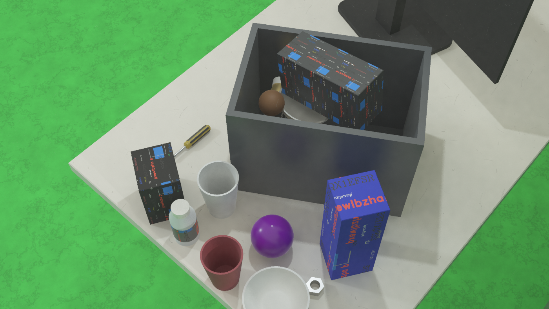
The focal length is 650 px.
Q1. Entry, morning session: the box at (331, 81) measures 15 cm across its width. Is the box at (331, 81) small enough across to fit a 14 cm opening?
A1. no

